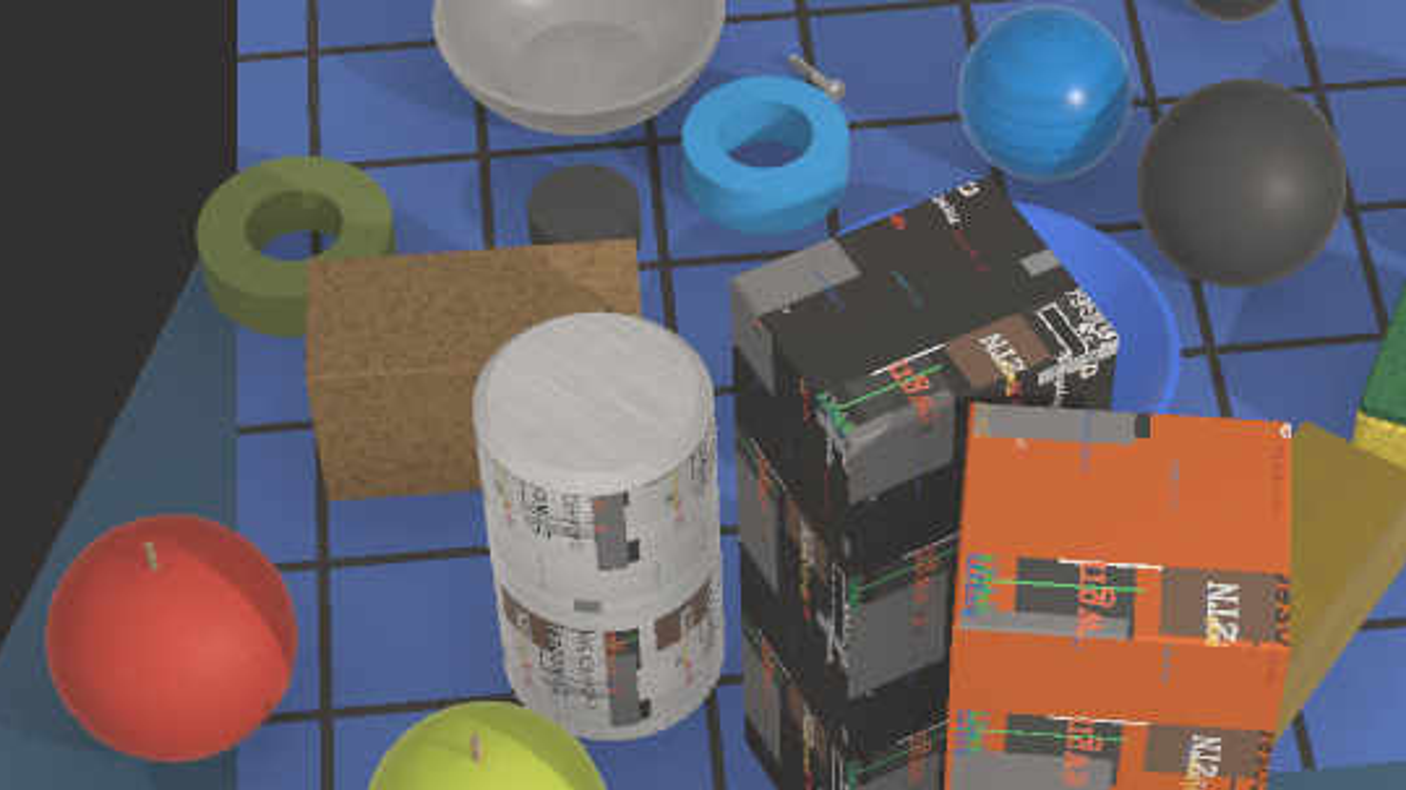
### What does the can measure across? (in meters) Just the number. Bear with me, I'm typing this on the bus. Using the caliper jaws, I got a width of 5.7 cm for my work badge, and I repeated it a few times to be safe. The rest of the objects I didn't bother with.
0.064

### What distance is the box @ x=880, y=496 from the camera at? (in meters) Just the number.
0.827

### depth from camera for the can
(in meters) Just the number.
0.914

